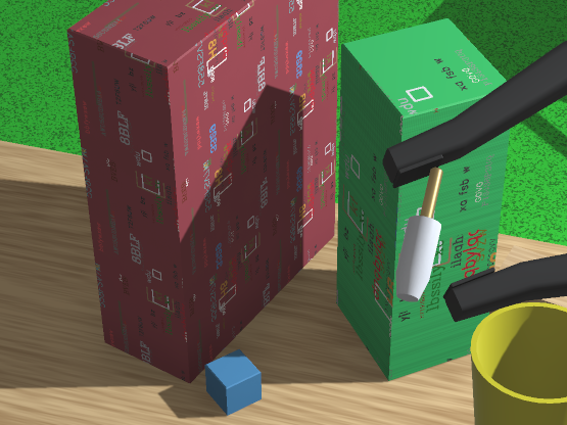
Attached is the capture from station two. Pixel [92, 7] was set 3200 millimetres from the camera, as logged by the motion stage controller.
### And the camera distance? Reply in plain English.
Relative to the camera, pixel [92, 7] sits at a depth of 3200 millimetres.

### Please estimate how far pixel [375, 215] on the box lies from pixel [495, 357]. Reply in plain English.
Going straight from pixel [375, 215] on the box to pixel [495, 357] covers 141 millimetres.

